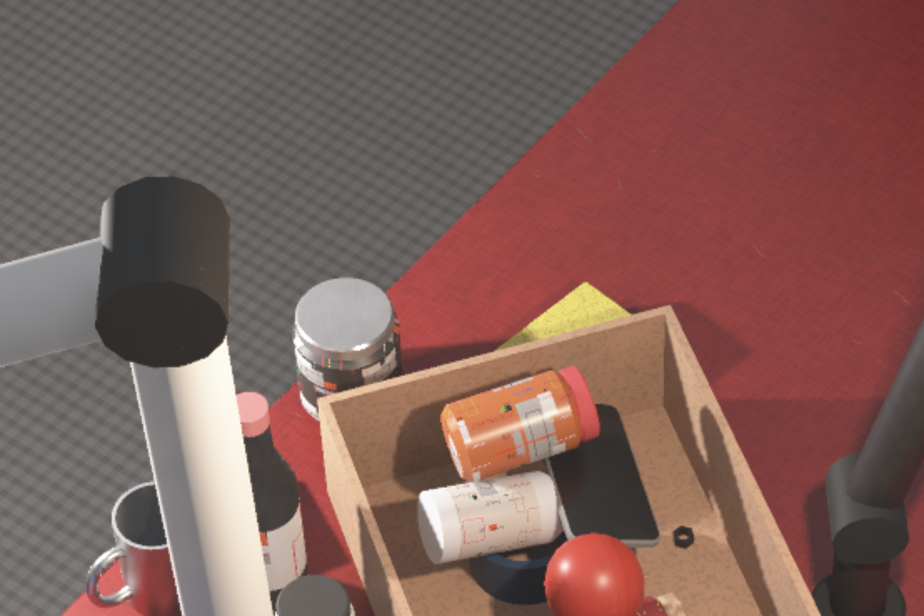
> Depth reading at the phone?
268 cm, roughly.
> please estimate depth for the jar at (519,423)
Estimated at 264 cm.
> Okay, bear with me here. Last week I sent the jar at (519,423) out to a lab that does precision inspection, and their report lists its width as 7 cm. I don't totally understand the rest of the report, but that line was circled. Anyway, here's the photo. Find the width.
7 cm wide.
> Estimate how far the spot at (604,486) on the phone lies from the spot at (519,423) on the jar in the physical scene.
I get 10 cm.
